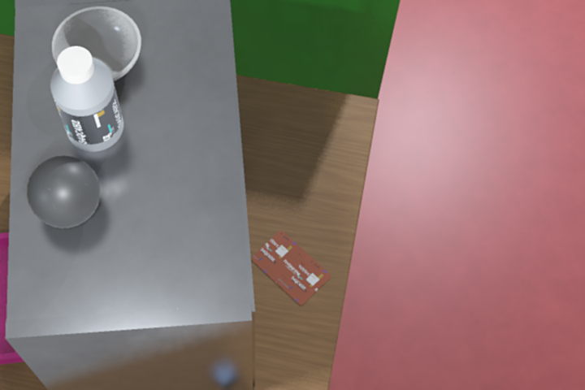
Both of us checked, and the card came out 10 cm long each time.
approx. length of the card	10 cm
